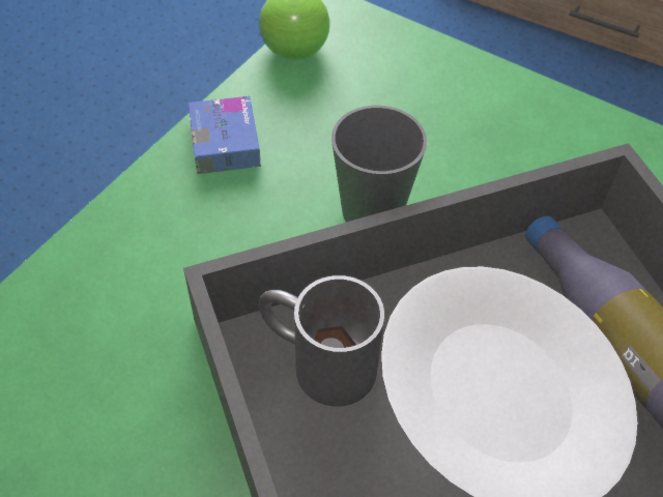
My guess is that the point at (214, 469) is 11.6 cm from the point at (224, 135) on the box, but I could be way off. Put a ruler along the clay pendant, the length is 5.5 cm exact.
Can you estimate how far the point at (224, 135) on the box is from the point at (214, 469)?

32.5 cm

